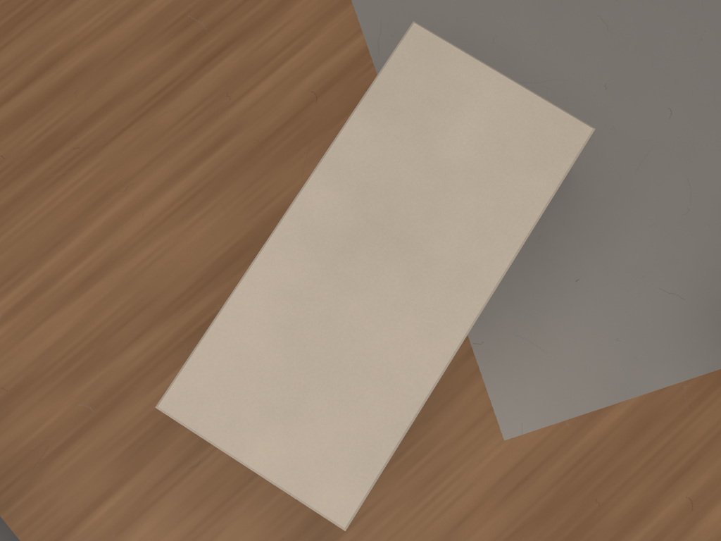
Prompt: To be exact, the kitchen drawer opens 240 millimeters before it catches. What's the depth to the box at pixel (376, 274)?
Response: 433 millimeters.

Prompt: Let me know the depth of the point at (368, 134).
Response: 444 millimeters.

